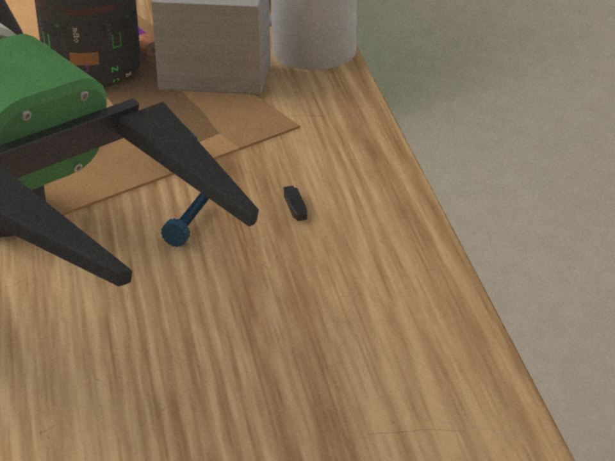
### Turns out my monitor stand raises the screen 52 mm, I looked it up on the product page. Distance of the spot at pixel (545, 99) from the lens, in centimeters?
The camera is 281.6cm from the spot at pixel (545, 99).

